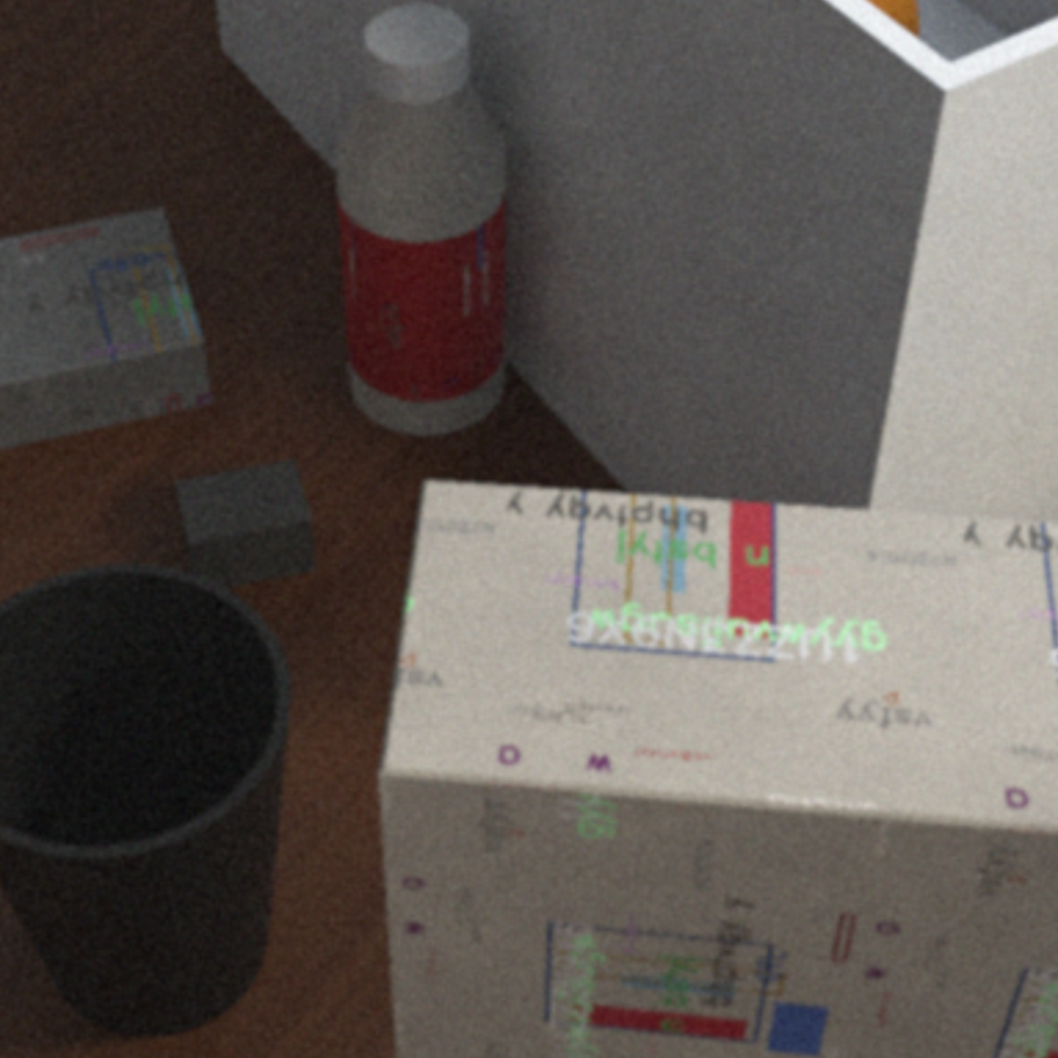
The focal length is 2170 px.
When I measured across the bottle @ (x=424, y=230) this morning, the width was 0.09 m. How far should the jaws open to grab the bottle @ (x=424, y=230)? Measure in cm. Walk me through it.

Actual size ~ 9.0 cm (your figure)
So the width is 9.0 cm.
